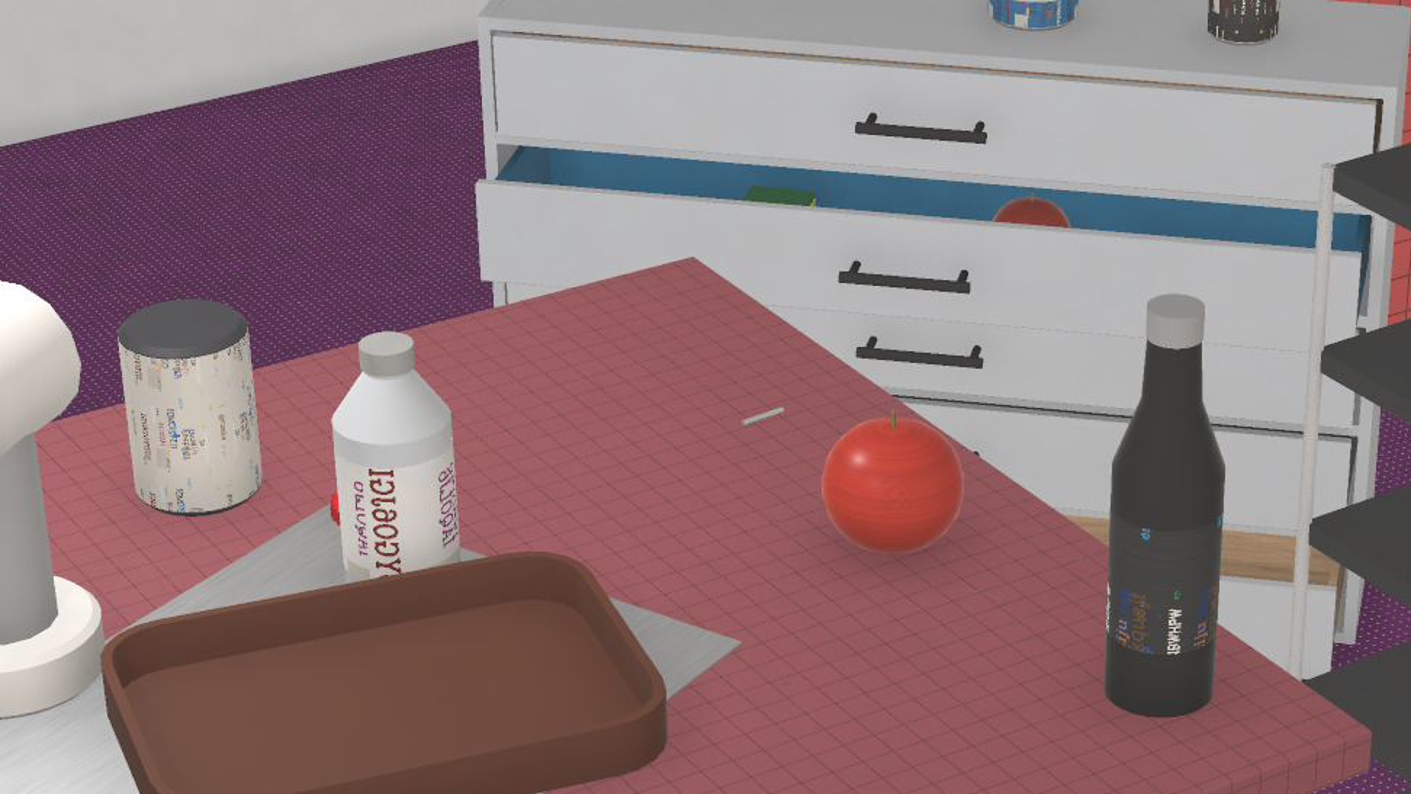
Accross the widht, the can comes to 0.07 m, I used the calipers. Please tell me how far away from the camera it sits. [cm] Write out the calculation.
Real span ≈ 7.0 cm (as stated)
Opposite edges: (127, 414), (254, 401)
Apparent span = √((254 − 127)² + (414 − 401)²) = 128 px
Focal length ≈ 3570 px
Depth = focal length × real span / apparent span = 3570 × 7.0 / 128 = 195.2 cm
